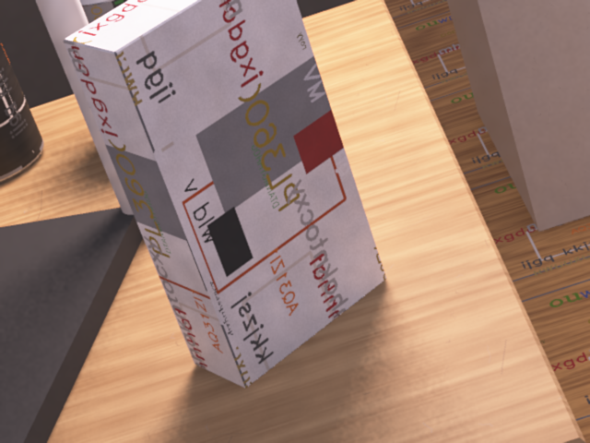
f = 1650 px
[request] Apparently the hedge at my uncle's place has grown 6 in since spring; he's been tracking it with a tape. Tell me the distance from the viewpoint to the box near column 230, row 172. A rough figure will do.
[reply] 29 in
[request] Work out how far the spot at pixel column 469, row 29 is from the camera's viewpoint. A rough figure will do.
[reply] 94 in
